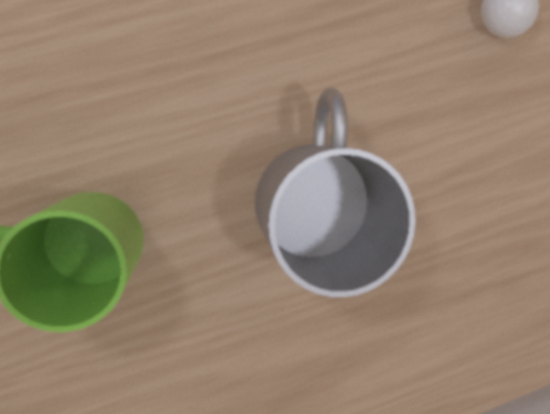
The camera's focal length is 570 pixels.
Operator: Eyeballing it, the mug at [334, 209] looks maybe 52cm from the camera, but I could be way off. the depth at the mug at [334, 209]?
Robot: around 41.6cm
